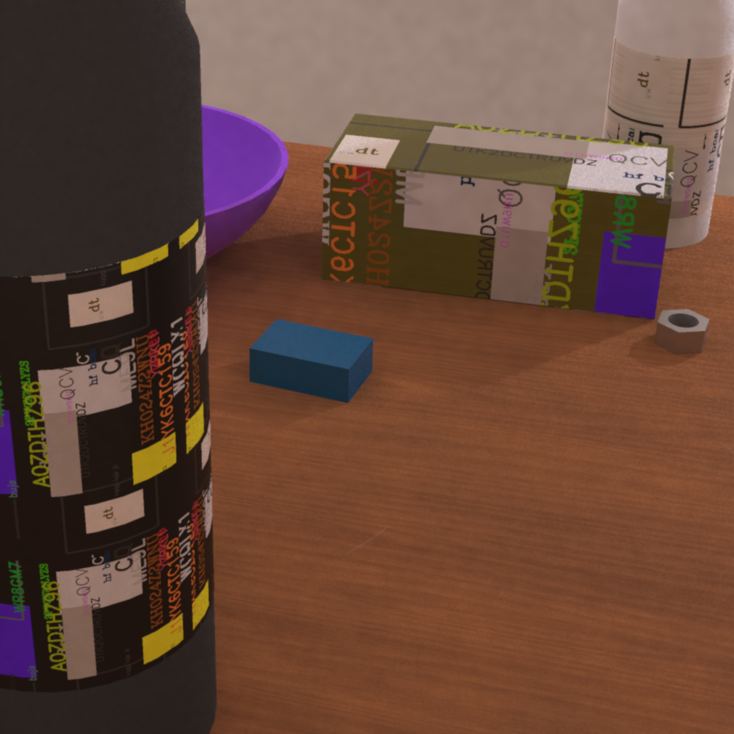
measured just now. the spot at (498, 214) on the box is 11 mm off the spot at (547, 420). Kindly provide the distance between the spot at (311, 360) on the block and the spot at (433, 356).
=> ~5.9 cm
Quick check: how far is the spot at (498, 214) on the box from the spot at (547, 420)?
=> About 10.6 cm, going by the photo. Is 11 mm a typo?
